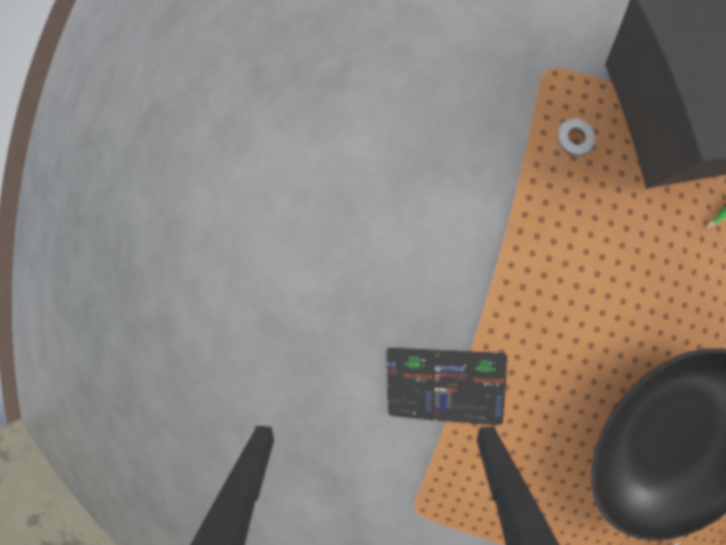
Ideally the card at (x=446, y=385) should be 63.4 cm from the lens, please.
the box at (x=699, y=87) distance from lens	11.6 cm
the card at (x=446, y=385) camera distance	25.9 cm
